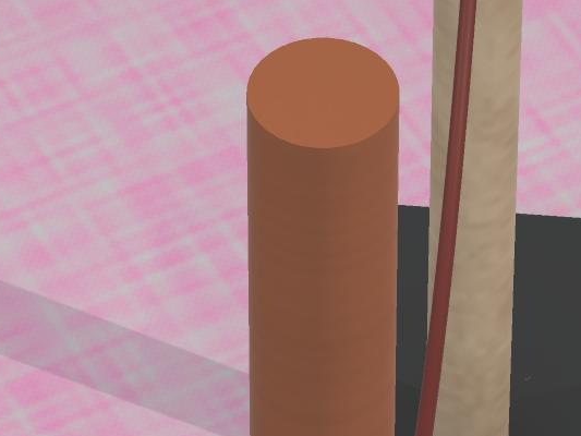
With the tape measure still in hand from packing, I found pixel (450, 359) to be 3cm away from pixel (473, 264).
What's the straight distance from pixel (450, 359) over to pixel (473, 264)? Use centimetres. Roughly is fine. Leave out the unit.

3

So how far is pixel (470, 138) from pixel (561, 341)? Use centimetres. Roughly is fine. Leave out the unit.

11

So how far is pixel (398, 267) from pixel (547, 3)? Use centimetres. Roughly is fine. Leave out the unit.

10

